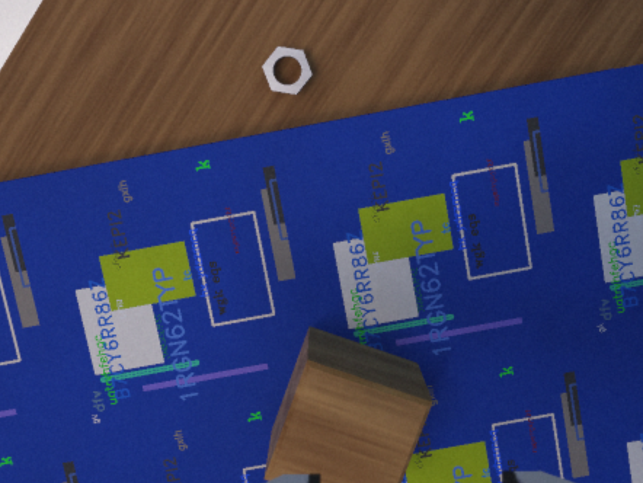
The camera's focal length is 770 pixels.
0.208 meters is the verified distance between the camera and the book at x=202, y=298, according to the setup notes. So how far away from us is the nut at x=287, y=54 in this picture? 0.216 meters
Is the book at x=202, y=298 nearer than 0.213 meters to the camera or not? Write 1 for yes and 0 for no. 1
